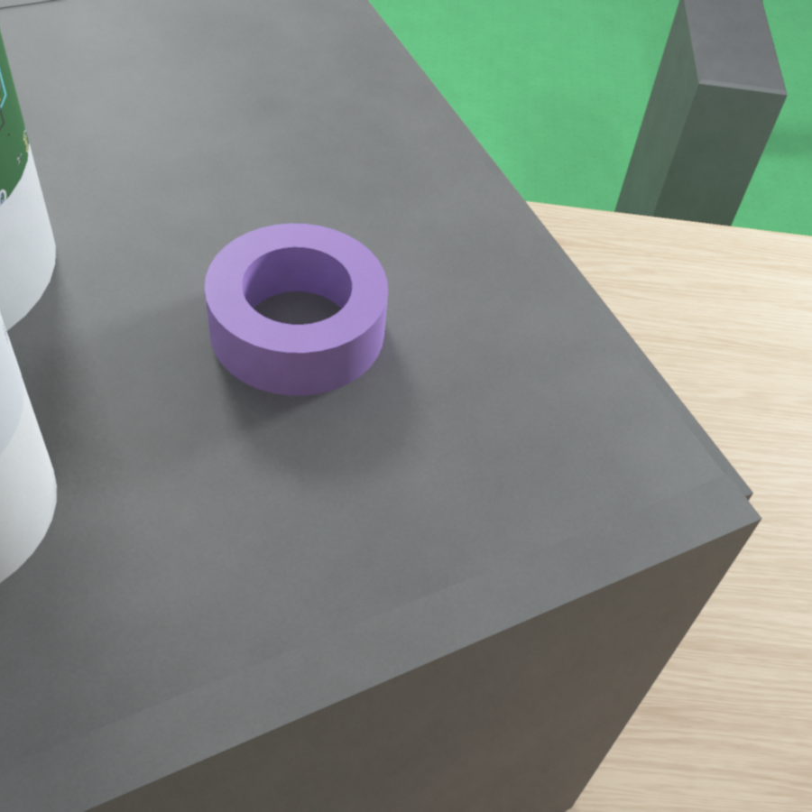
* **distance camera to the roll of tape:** 281 mm
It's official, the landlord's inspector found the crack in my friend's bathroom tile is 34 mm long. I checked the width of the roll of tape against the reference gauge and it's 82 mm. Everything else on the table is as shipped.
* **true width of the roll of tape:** 82 mm
